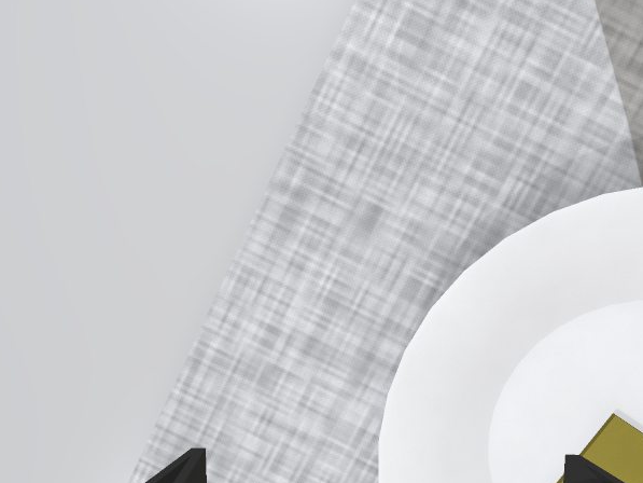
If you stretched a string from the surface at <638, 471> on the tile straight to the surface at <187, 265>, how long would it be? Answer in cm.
21.9 centimetres
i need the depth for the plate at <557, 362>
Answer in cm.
24.1 centimetres
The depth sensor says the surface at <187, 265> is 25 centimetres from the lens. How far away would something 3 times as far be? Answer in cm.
75 centimetres
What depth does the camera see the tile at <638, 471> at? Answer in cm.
23.9 centimetres
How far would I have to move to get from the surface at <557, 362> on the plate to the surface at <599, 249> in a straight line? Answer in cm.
5.3 centimetres
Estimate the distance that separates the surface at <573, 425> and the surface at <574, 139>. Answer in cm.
12.3 centimetres
